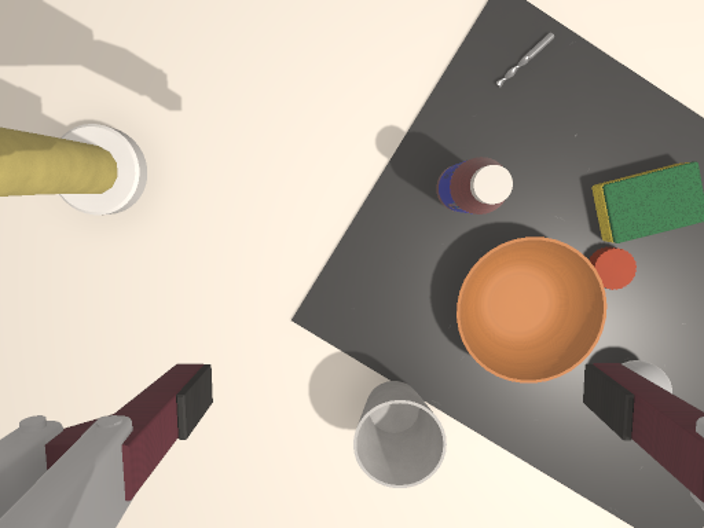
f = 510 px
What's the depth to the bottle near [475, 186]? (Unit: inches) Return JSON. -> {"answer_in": 15.5}
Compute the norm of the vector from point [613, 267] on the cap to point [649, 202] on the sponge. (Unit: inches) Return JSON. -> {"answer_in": 2.8}
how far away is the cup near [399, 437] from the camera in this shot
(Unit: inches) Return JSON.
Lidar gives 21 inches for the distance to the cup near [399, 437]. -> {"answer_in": 21}
